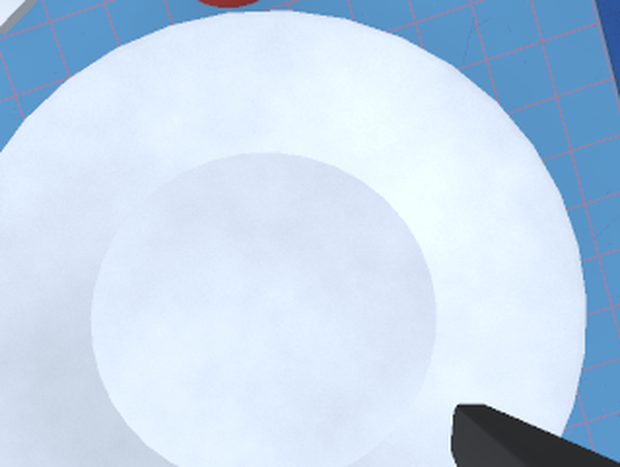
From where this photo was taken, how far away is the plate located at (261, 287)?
Maybe 275 mm.
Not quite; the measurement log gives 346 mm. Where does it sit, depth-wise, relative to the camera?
346 mm from the camera.
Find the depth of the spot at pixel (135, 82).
304 mm.
